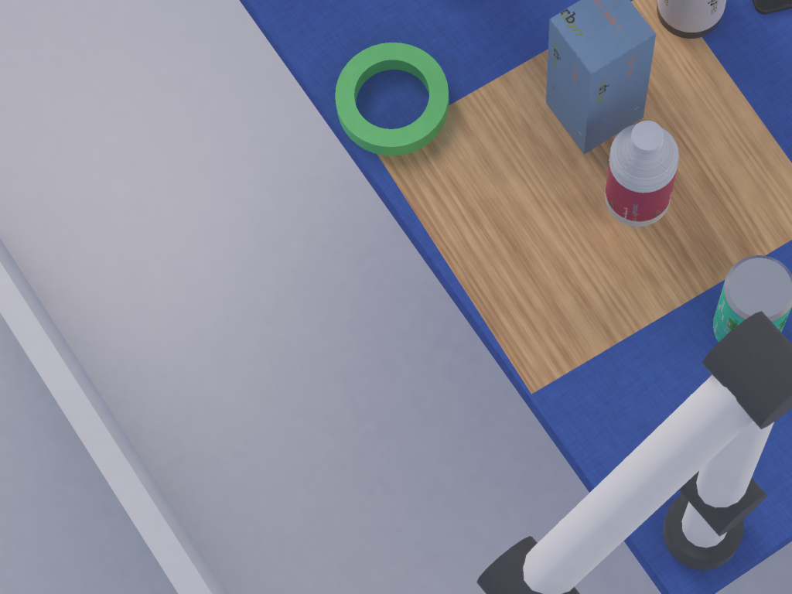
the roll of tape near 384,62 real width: 0.4 feet
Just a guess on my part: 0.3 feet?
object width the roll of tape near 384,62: 0.4 feet
